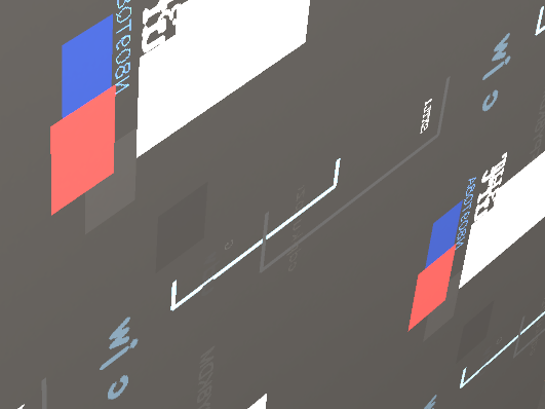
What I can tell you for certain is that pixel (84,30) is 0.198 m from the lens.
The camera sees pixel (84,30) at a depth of 0.198 m.
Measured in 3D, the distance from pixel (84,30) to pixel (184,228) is 0.043 m.
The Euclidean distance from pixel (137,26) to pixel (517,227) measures 0.132 m.
